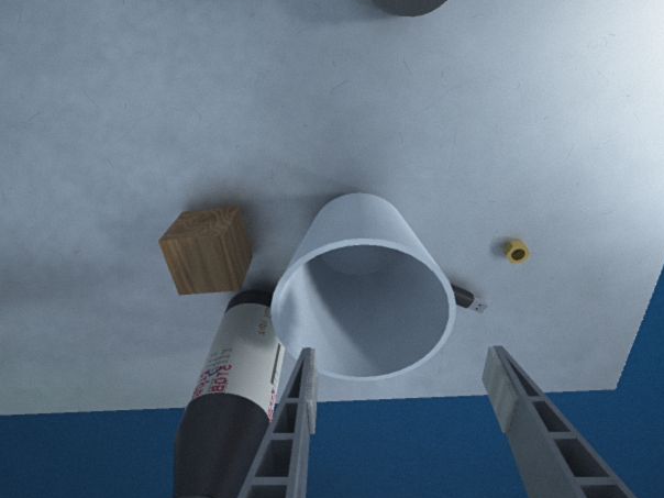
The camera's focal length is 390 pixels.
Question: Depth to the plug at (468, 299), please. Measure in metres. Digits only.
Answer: 0.264

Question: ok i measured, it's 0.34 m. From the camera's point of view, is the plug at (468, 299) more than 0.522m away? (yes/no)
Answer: no

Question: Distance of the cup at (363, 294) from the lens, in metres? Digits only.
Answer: 0.322

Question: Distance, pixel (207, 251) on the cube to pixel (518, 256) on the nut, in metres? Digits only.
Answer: 0.248

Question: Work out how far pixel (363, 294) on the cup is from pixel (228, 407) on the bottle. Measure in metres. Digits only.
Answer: 0.132

